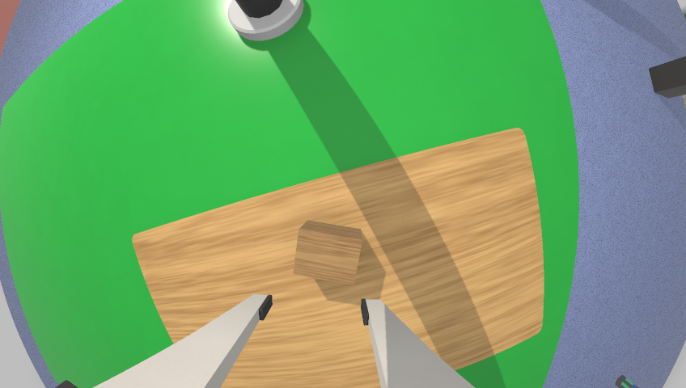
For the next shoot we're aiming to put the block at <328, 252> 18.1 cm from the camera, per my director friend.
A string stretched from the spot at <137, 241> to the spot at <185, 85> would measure 21.7 cm.
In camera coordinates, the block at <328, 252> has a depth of 22.6 cm.
